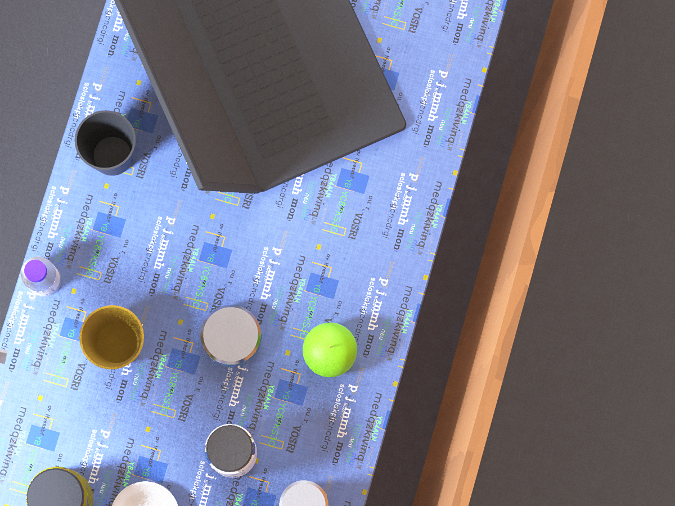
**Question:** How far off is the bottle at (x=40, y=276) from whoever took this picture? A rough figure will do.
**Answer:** The z-distance from the camera to the bottle at (x=40, y=276) is 9 feet.

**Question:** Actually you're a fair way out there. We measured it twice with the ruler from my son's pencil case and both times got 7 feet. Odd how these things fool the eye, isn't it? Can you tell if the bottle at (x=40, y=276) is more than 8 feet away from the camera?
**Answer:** no

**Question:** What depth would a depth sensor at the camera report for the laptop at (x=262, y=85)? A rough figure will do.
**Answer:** Relative to the camera, the laptop at (x=262, y=85) sits at a depth of 7 feet.

